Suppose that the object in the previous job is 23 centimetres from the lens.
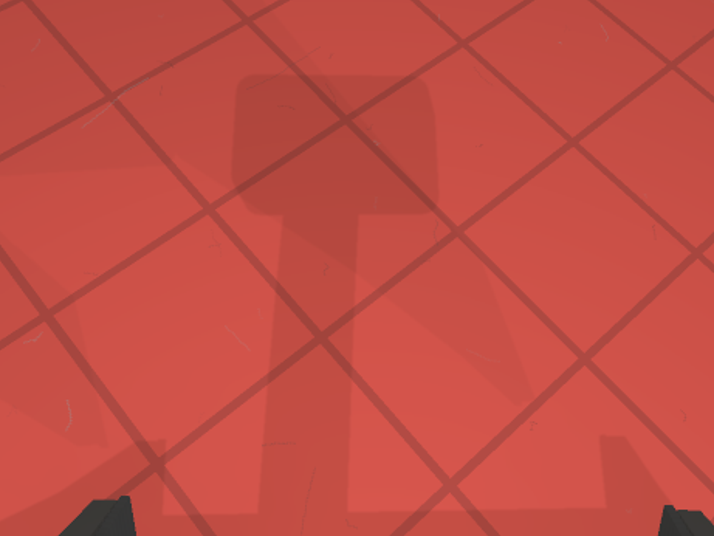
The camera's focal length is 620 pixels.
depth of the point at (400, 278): 16 centimetres.
